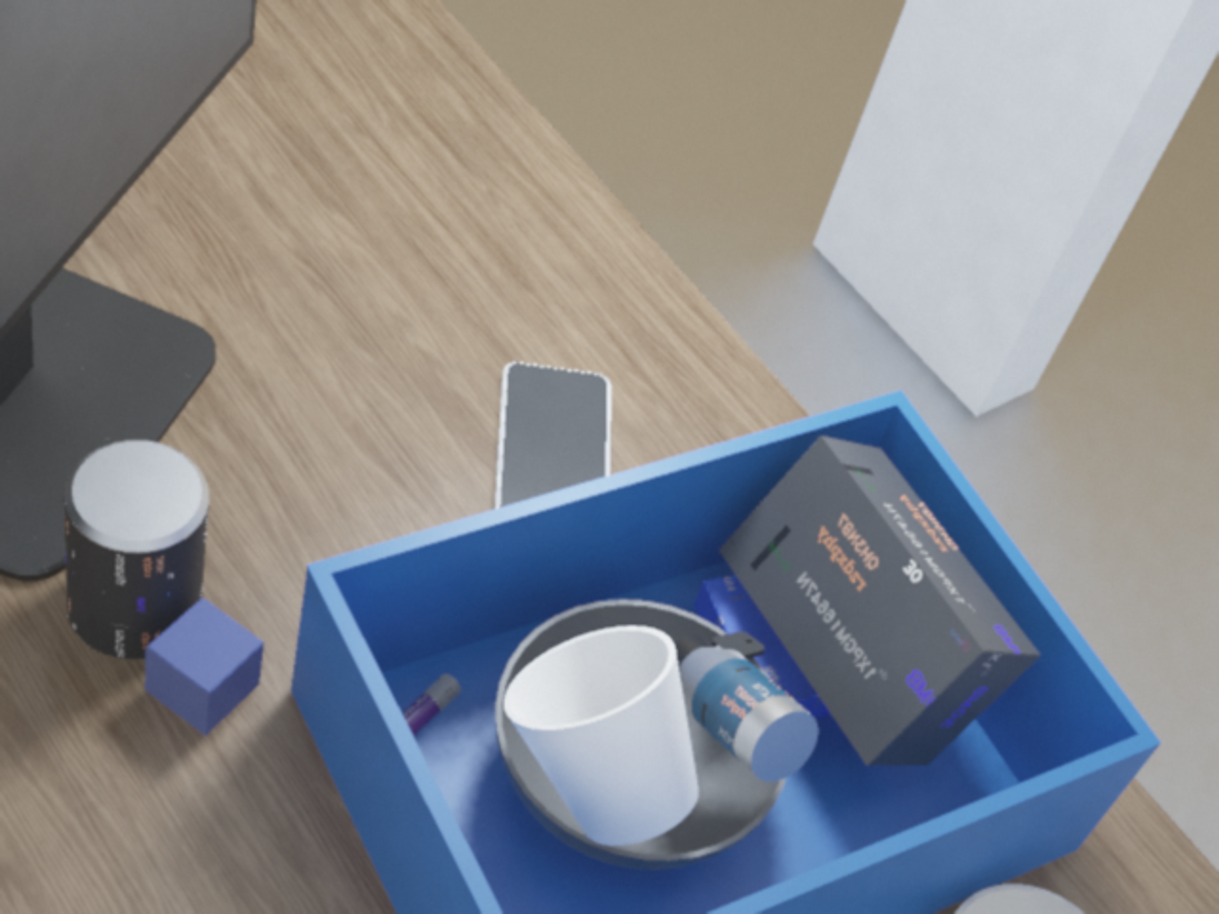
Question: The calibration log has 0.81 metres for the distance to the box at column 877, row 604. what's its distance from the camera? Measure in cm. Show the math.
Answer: Depth = 81.0 cm (from the question)
No estimate is needed, so the answer is 81.0 cm.
